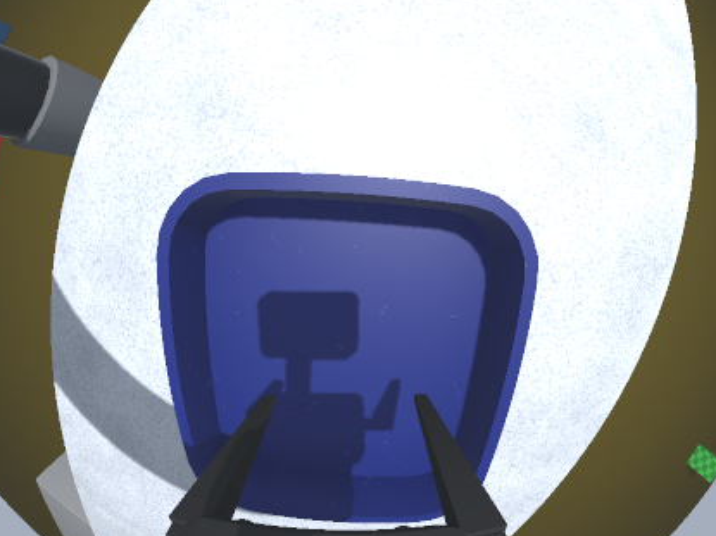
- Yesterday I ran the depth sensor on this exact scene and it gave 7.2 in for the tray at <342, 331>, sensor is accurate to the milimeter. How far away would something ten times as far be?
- It works out to 72 in.
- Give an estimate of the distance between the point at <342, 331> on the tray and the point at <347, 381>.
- Straight line: 1.3 in.
